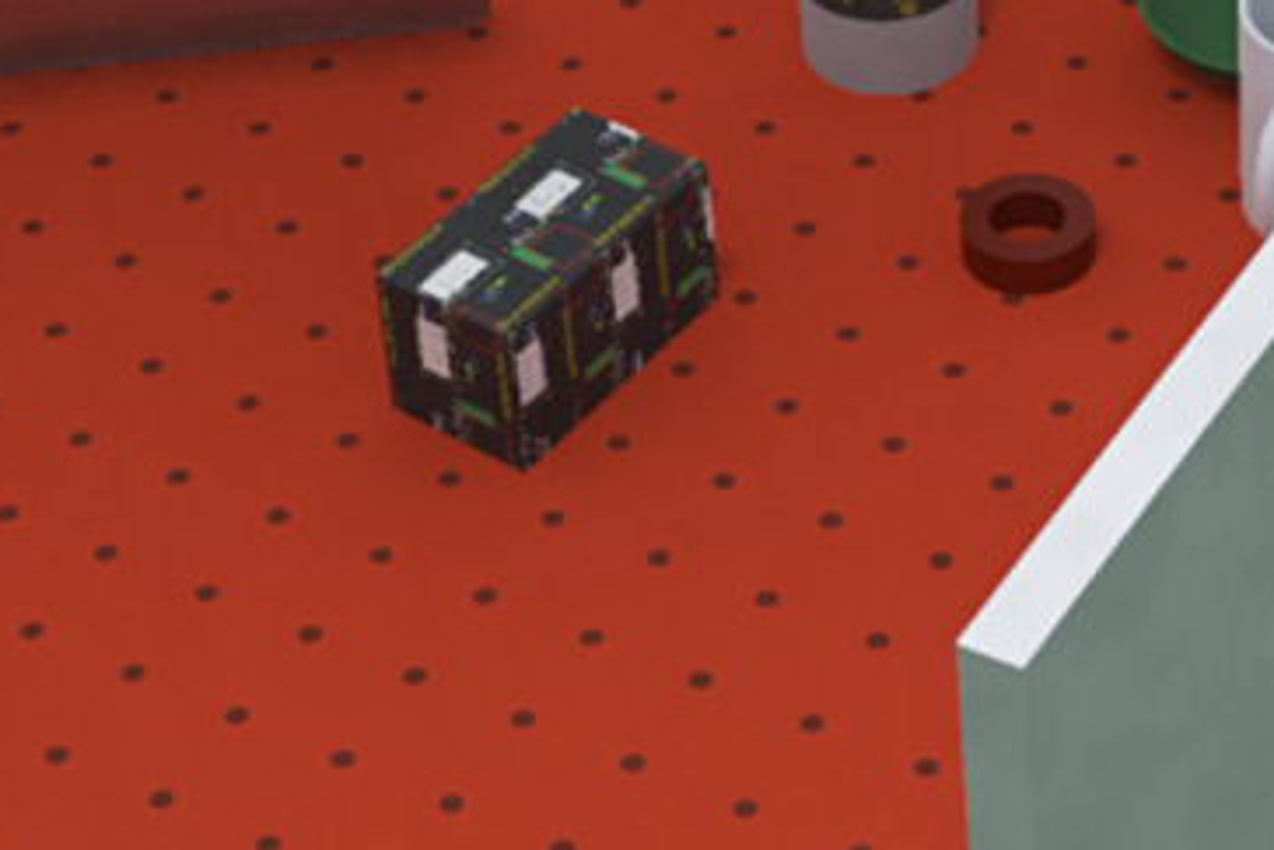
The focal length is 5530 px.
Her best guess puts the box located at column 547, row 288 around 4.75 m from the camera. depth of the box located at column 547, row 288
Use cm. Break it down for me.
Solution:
Physical span ≈ 9.8 cm
Edges: (467, 196), (629, 375)
Apparent span = √((629 - 467)² + (375 - 196)²) = 241 px
Depth = focal length × physical span / apparent span = 5530 × 9.8 / 241 = 224.9 cm
